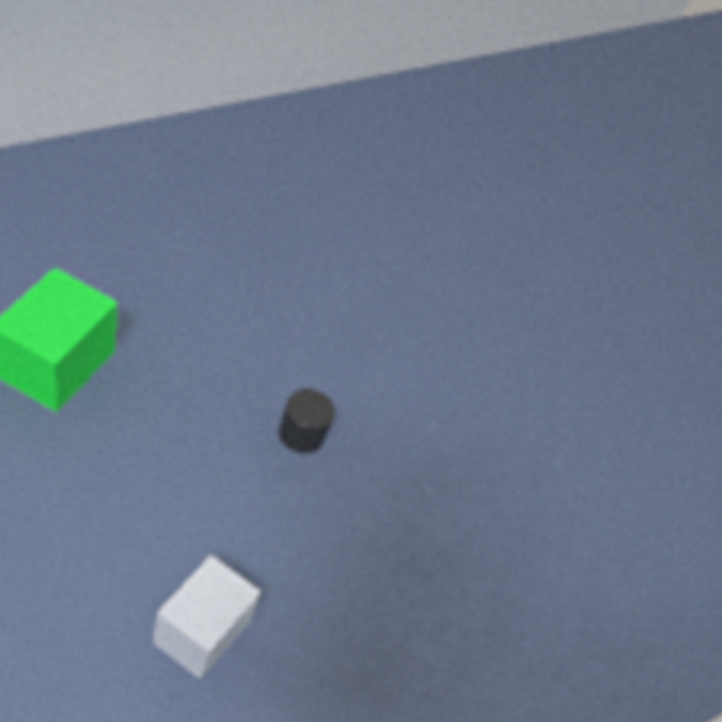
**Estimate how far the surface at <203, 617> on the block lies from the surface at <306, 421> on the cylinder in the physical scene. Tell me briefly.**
About 148 millimetres, straight-line.

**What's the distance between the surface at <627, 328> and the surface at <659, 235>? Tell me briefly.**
Straight line: 117 millimetres.

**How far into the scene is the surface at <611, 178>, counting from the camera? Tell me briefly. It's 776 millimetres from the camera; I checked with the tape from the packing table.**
It's 776 millimetres.

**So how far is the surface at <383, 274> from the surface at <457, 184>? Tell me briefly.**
125 millimetres

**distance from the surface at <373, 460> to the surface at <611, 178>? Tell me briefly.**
366 millimetres

